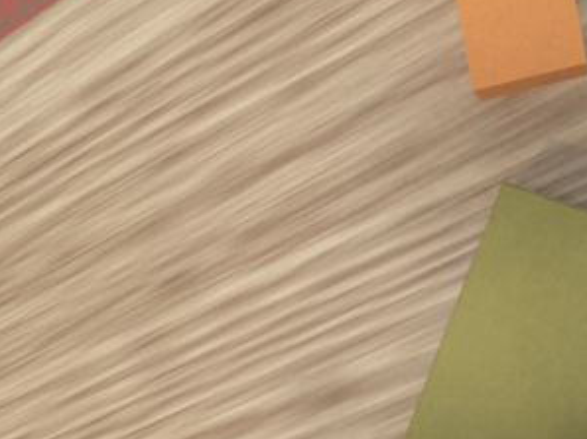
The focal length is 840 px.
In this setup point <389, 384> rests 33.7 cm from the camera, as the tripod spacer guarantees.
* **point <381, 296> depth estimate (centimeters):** 33.9
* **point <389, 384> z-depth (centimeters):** 33.7
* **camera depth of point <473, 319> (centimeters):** 29.9
